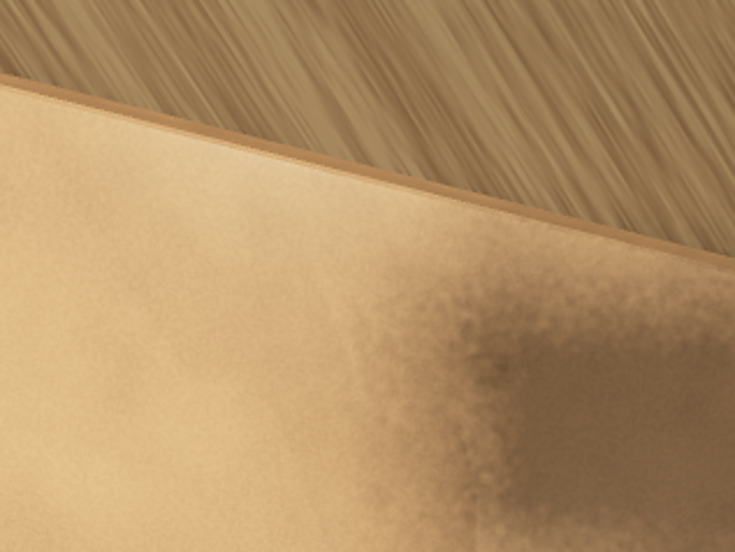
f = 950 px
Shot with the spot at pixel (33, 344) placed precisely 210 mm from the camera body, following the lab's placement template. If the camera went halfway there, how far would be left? That comes to 105 mm.
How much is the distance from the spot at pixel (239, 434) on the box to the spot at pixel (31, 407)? 46 mm
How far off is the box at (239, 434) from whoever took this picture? 210 mm.
